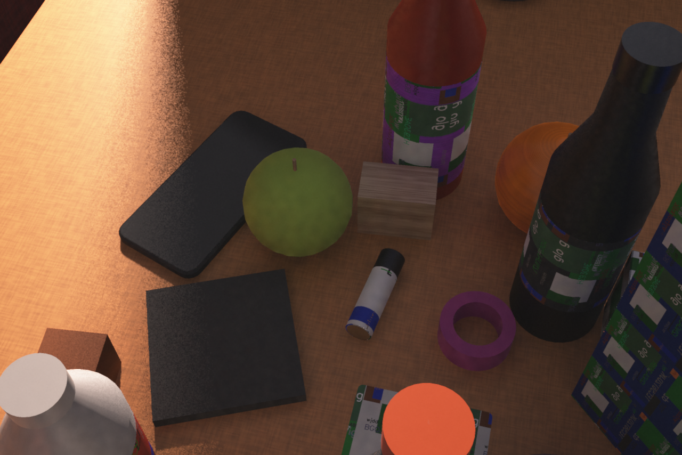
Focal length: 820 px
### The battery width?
about 1.8 cm

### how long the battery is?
about 6.7 cm

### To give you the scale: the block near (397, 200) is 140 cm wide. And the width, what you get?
About 5.3 cm, going by the photo. Is 140 cm a typo?

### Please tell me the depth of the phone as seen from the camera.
about 60.5 cm

